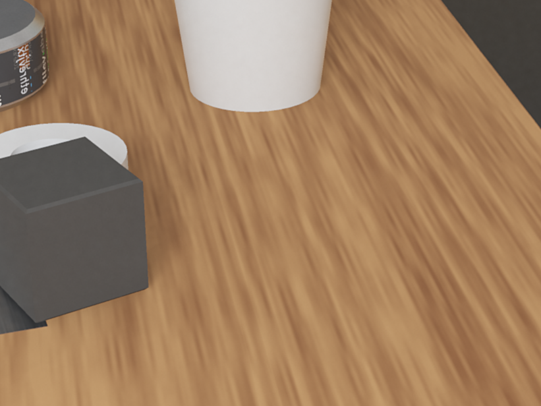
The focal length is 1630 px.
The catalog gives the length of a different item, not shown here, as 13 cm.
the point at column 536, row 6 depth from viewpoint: 335 cm.
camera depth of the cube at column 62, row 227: 57 cm.
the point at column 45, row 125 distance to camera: 69 cm.
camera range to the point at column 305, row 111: 74 cm.
